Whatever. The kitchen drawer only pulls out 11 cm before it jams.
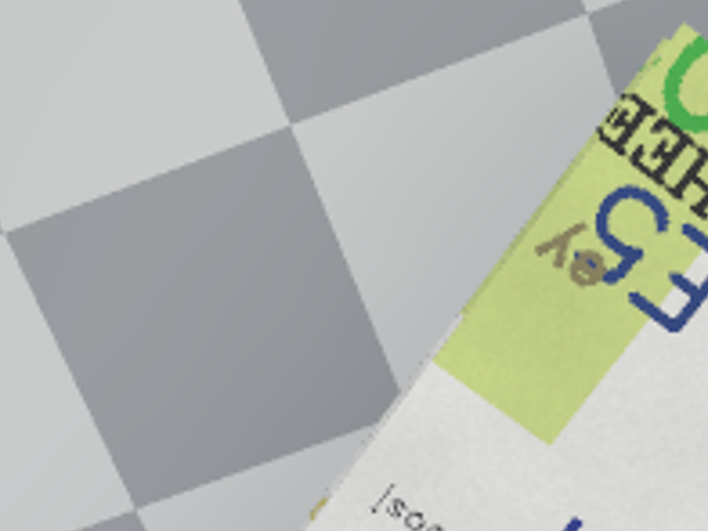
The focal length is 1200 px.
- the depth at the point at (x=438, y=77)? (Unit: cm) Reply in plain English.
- The depth is 15.9 cm.
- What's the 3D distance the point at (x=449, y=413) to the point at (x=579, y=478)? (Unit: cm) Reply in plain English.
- Roughly 1.6 cm.
